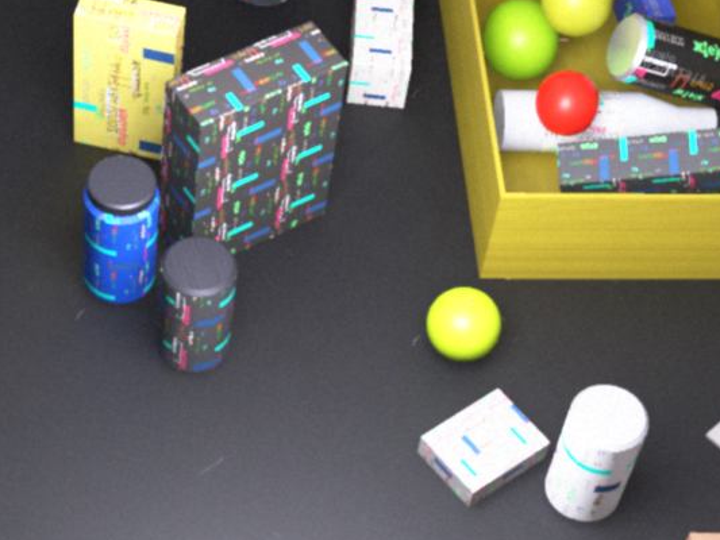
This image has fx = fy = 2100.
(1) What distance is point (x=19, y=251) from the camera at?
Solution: 1.94 m
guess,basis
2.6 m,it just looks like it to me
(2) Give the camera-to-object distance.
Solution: 1.94 m
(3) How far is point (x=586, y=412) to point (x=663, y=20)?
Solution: 0.53 m
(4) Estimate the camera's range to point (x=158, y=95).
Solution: 1.96 m
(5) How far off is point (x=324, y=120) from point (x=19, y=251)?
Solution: 0.31 m
